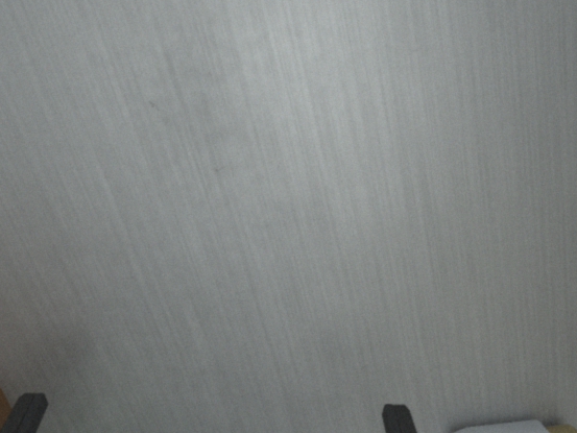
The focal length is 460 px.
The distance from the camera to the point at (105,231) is 13.6 centimetres.
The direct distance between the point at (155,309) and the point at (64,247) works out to 3.4 centimetres.
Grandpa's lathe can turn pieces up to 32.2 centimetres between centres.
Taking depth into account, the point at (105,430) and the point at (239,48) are 13.6 centimetres apart.
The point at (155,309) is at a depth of 14.6 centimetres.
